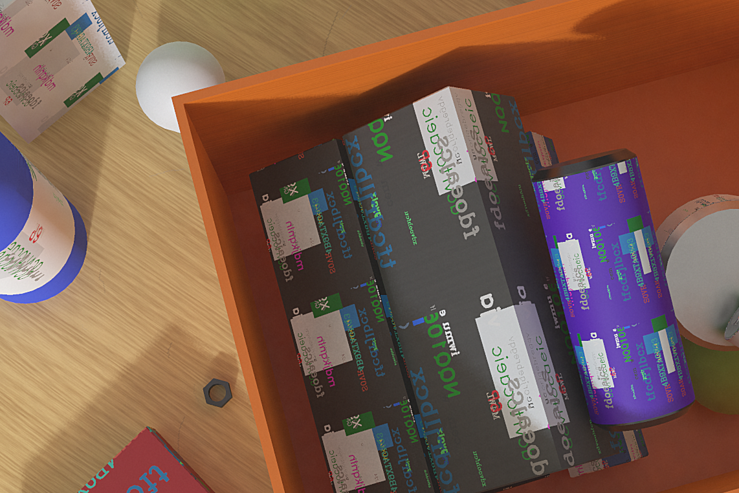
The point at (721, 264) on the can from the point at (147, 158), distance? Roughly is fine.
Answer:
37cm
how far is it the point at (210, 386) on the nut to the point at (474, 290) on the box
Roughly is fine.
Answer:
24cm
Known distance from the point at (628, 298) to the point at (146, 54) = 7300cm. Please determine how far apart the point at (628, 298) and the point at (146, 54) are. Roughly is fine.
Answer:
About 39cm, going by the photo. Is 7300cm a typo?
